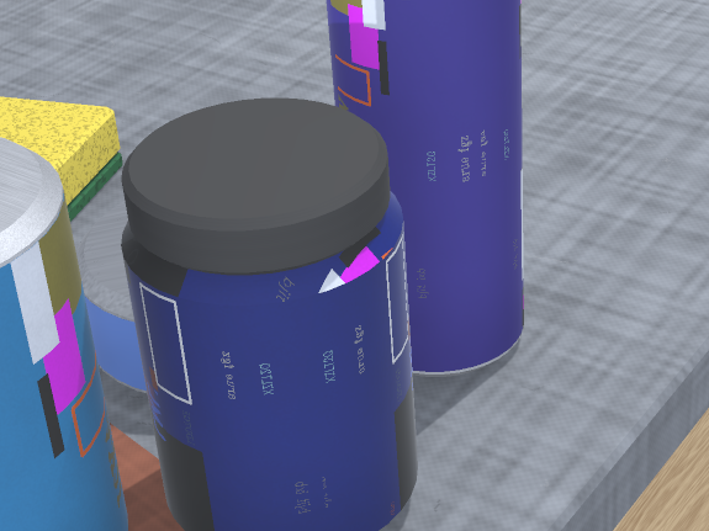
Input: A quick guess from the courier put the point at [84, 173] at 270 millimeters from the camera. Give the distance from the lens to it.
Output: 554 millimeters
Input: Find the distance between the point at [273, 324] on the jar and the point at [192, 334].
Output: 20 millimeters
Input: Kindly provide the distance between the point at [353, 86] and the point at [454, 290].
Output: 67 millimeters
